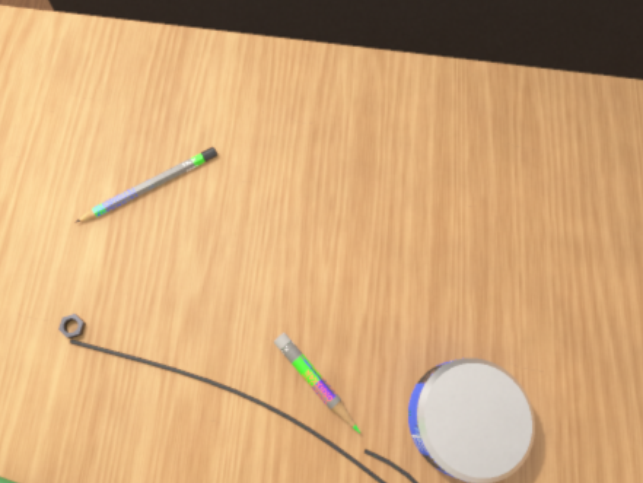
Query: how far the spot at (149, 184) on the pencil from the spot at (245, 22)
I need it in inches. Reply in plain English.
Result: Looks like 15.8 in.
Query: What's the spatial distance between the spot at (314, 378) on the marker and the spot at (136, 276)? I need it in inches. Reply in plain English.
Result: Straight line: 6.4 in.
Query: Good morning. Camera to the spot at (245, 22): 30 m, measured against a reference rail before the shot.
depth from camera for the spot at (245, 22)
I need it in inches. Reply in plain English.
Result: 30 m can't be right. It looks like about 29.5 in.
